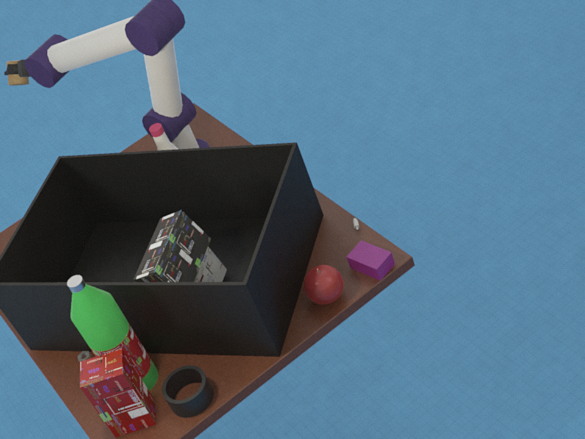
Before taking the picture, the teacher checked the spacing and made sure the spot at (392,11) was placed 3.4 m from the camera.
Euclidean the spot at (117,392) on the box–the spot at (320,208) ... 0.5 m
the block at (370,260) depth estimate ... 1.7 m
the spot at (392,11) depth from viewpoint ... 3.4 m
